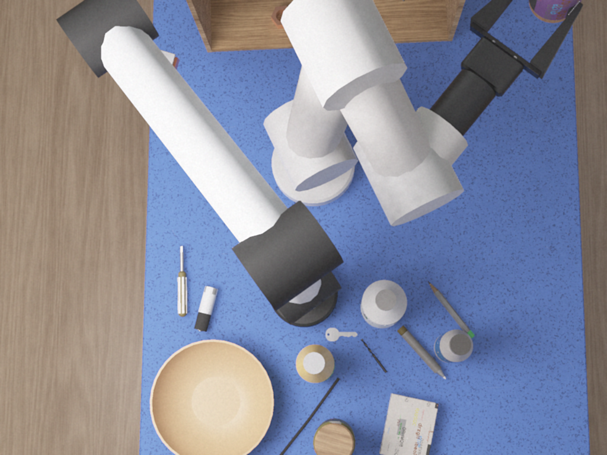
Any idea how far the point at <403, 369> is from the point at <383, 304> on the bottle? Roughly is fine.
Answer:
About 18 centimetres
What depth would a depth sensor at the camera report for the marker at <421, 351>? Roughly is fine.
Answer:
About 147 centimetres
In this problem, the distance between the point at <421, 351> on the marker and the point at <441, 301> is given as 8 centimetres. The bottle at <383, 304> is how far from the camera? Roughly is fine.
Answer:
About 126 centimetres
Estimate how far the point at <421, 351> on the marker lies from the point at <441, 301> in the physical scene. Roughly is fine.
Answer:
8 centimetres
